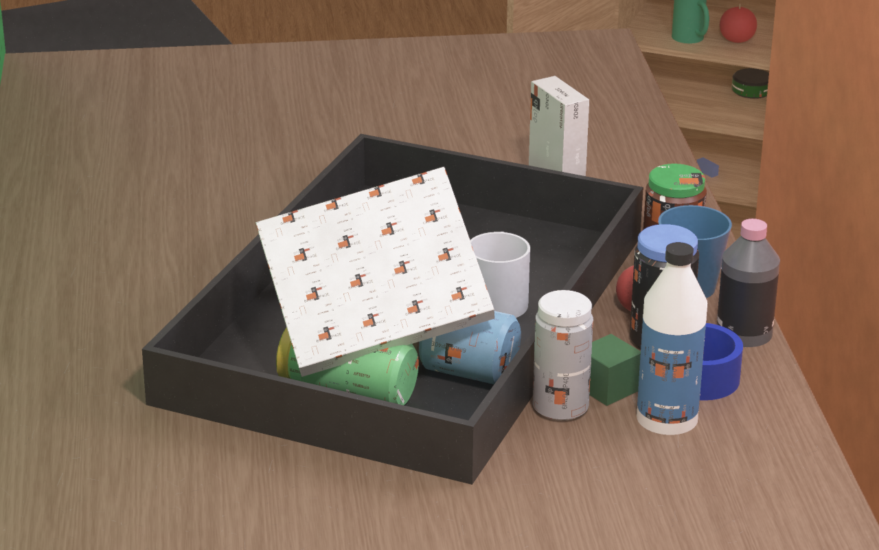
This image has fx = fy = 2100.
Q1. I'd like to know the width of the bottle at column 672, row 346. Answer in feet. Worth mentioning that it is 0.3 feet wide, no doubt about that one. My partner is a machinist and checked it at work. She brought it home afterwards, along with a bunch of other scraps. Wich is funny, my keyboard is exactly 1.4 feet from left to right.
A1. 0.3

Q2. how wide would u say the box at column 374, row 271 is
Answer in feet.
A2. 1

